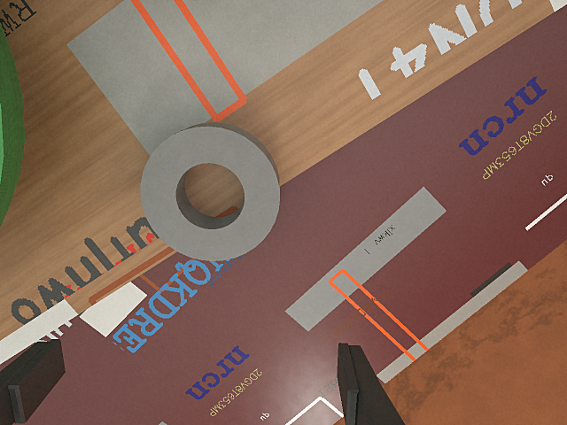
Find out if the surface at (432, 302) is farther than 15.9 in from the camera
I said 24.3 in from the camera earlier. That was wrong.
No
